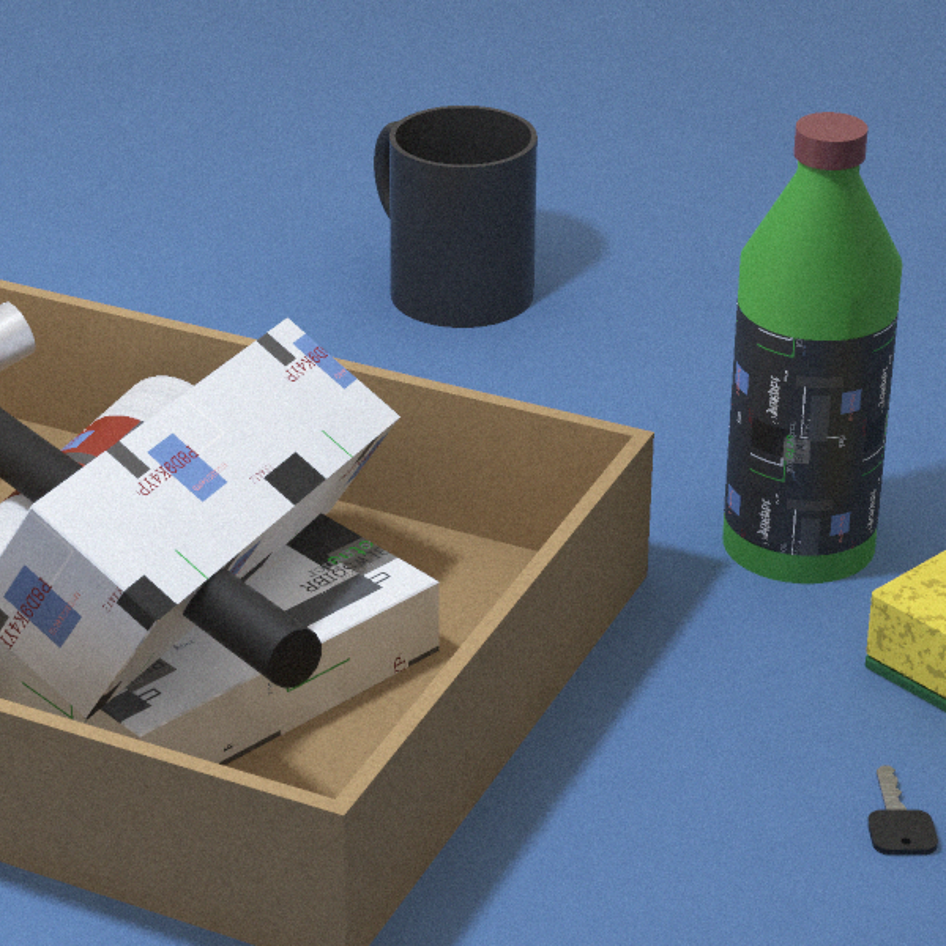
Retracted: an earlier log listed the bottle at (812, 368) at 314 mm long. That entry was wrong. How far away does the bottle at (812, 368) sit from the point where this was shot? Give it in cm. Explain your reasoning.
Physical size ~ 21.3 cm
Edge pixels: (791, 582), (835, 113)
Size in pixels = sqrt((835 - 791)**2 + (582 - 113)**2) = 471 px
Focal length ~ 2900 px
Distance from the camera = focal length * physical size / size in pixels = 2900 * 21.3 / 471 = 131.1 cm
